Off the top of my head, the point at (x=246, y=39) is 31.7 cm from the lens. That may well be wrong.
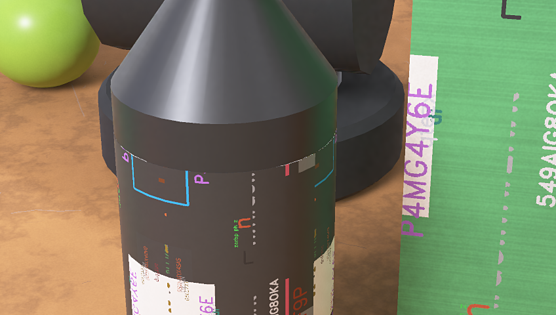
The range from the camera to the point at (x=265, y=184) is 32.1 cm.
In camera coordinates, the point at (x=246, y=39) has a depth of 31.6 cm.
